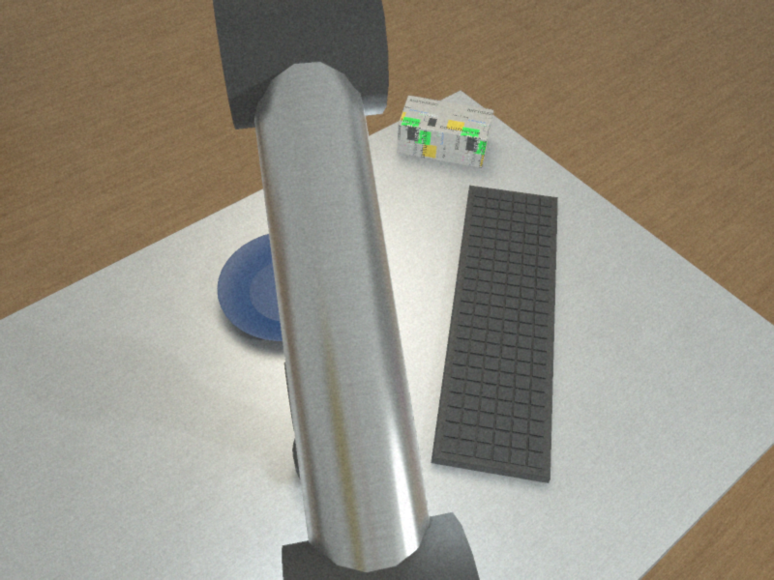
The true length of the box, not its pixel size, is 13.5 cm.
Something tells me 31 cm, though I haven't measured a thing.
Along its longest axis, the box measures 13.5 cm.
